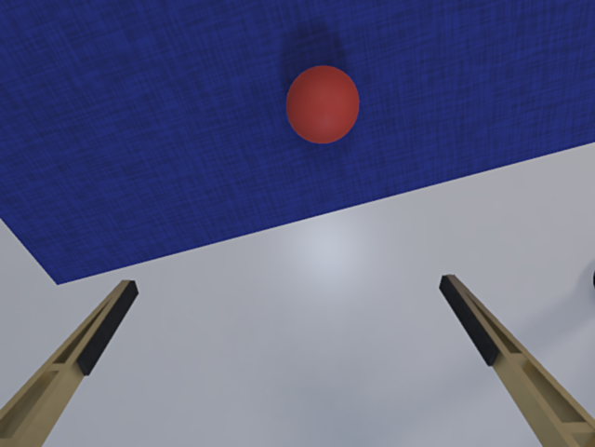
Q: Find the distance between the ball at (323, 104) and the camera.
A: 6.6 inches.
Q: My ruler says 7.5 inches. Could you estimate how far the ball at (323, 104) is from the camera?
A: 7.5 inches.
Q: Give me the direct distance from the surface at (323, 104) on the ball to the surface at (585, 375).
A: 19.7 inches.
